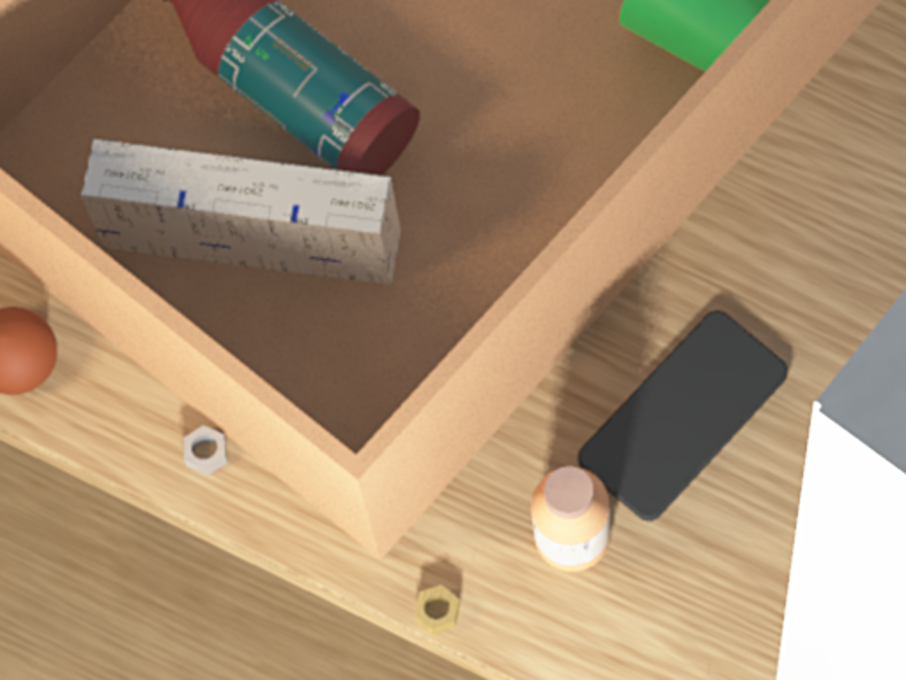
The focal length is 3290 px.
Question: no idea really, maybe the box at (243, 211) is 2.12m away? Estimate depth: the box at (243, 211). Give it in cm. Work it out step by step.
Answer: Actual size ~ 20.0 cm
Edges: (82, 191), (399, 232)
Size in the image = sqrt((399 - 82)**2 + (232 - 191)**2) = 320 px
Distance from the camera = focal length * actual size / size in the image = 3290 * 20.0 / 320 = 205.6 cm
